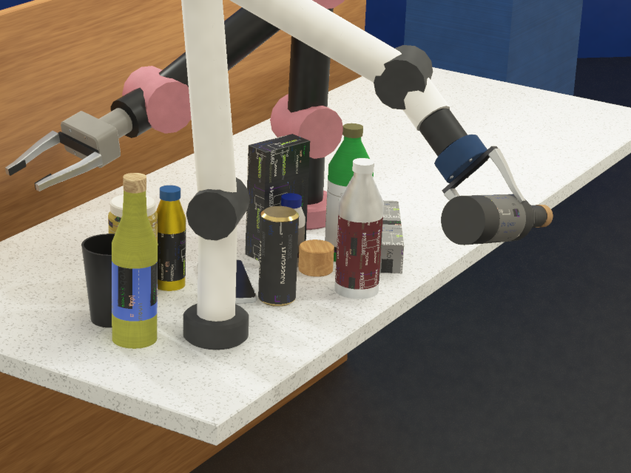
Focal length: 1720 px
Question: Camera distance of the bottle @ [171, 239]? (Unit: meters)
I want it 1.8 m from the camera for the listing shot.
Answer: 2.42 m from the camera.

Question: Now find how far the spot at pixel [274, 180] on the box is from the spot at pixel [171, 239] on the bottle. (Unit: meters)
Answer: That's roughly 0.2 m.

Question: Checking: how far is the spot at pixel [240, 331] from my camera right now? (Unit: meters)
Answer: 2.29 m, roughly.

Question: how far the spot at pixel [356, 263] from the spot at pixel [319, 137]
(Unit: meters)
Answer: Somewhere around 0.29 m.

